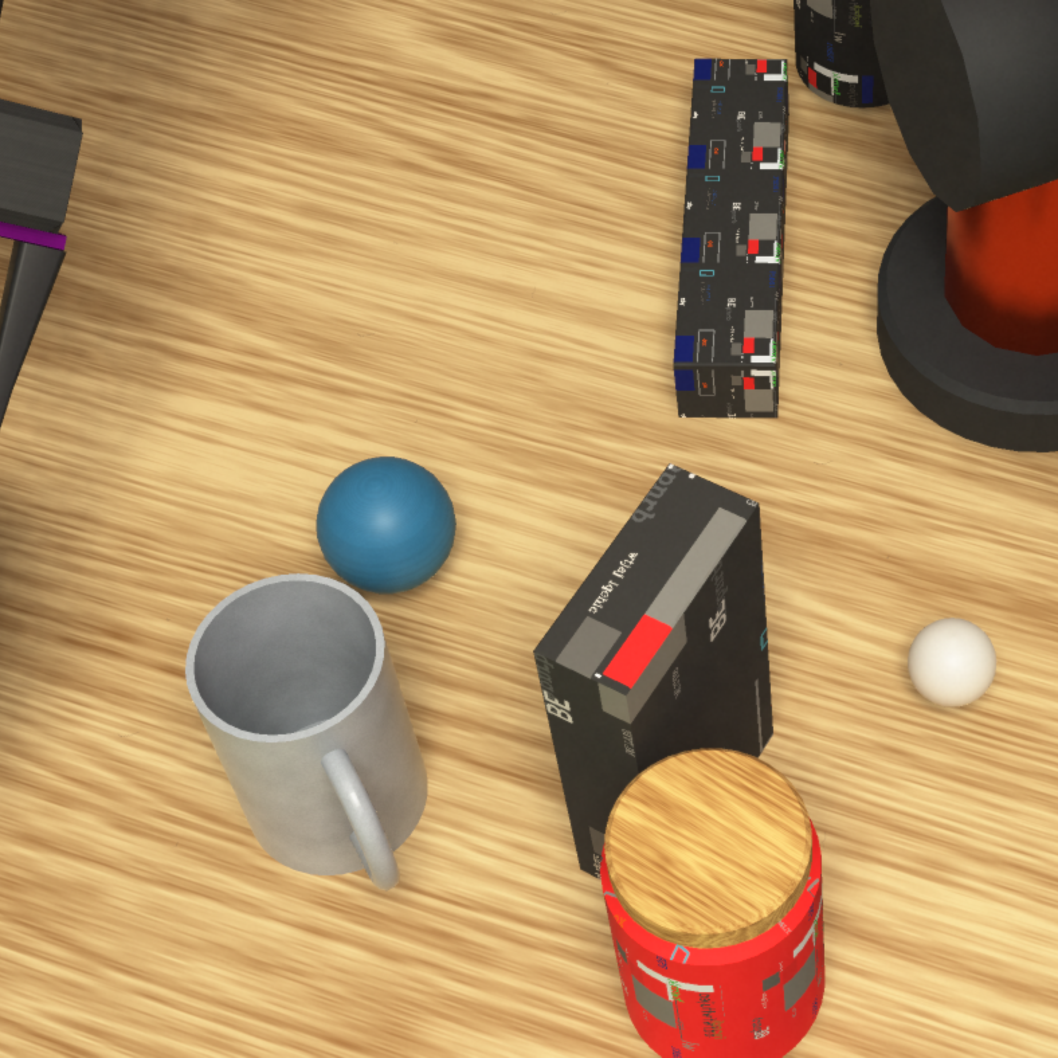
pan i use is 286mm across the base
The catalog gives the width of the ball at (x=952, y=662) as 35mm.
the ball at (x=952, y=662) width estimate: 35mm
